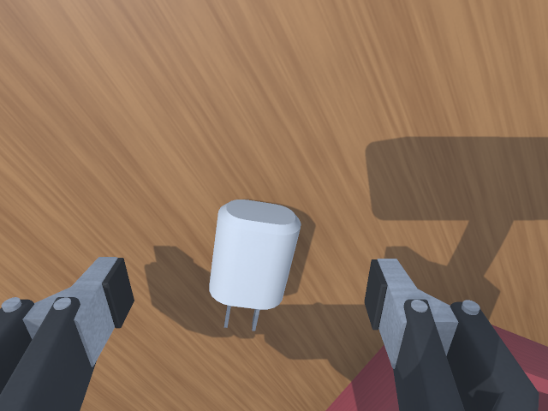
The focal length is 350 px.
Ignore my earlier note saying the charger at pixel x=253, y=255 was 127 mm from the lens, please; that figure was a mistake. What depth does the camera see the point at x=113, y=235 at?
The depth is 150 mm.
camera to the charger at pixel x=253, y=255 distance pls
Roughly 130 mm.
